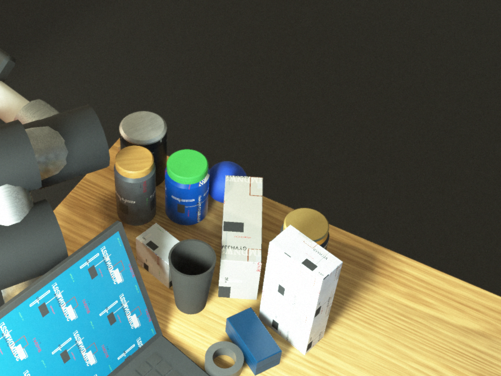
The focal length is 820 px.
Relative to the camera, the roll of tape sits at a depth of 44.1 inches.
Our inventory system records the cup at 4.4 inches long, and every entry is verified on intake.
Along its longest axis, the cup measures 4.4 inches.
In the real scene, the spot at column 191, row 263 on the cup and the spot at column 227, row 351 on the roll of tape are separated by 5.3 inches, point to point.
